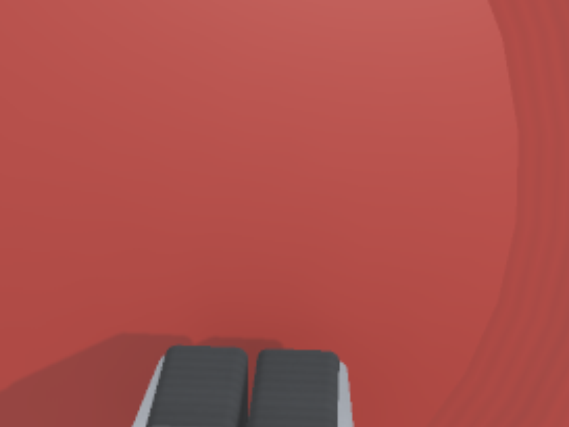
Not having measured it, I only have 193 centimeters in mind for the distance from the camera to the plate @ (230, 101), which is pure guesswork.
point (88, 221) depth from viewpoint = 14 centimeters
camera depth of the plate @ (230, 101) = 13 centimeters
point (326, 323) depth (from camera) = 14 centimeters
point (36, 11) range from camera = 13 centimeters
